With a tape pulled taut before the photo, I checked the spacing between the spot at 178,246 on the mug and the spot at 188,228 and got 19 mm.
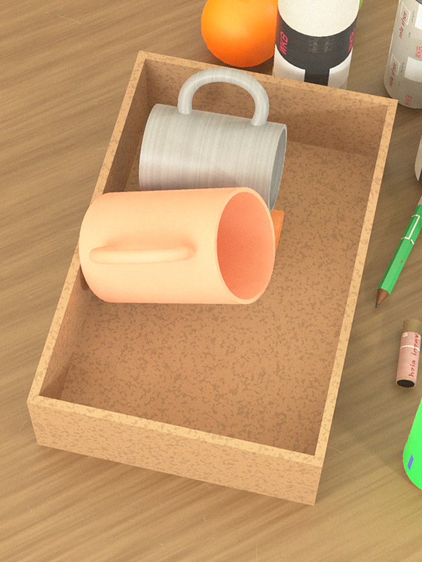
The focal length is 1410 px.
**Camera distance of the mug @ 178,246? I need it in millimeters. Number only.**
854

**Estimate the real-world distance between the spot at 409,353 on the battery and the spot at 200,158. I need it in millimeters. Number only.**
191

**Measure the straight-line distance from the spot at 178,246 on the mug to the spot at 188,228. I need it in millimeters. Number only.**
19

